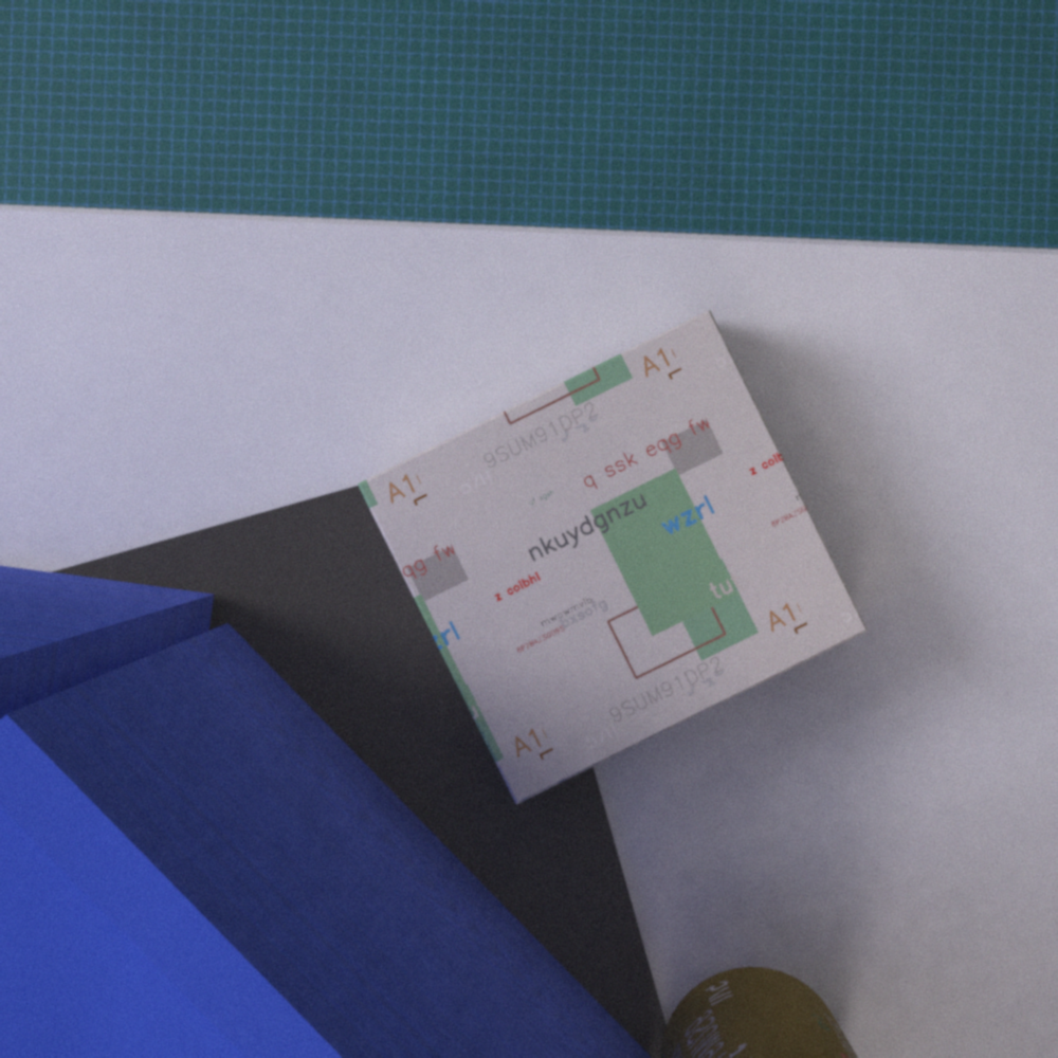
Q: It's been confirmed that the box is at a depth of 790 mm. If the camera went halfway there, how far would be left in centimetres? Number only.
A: 39.5
